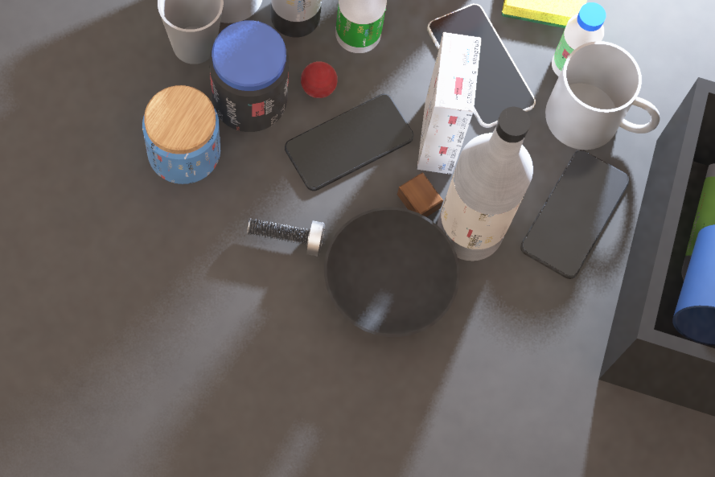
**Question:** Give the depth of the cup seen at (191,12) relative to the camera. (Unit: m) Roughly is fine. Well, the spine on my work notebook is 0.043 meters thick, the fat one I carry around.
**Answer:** It's about 1.7 meters away.

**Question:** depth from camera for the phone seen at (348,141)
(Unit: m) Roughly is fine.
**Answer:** That's 1.6 meters.

